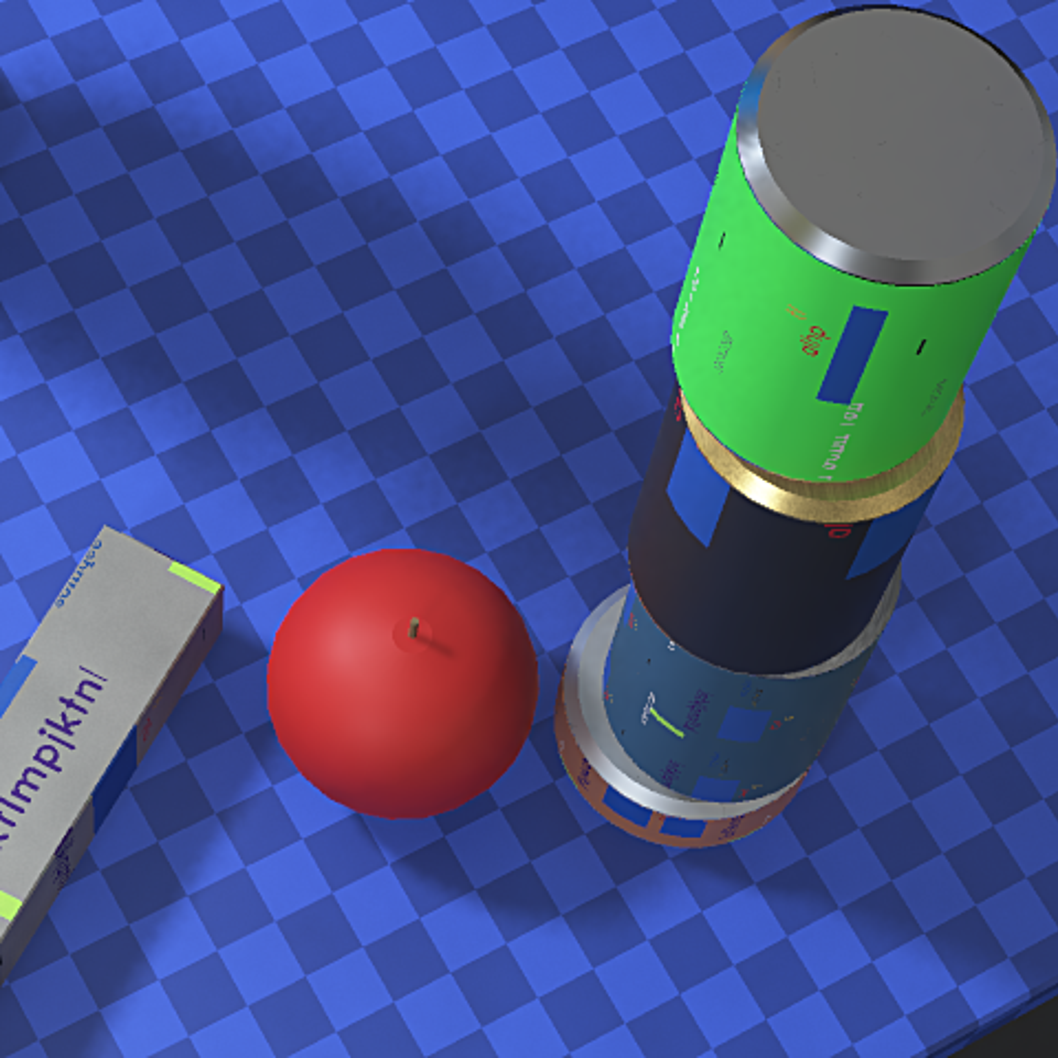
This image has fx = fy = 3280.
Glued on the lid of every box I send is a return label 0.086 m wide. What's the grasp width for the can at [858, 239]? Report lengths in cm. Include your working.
Distance ≈ 75.3 cm
Endpoints: (717, 176), (994, 311)
Size in pixels = √((994 − 717)² + (311 − 176)²) = 308 px
Actual size = distance × size in pixels / focal length = 75.3 × 308 / 3280 = 7.1 cm
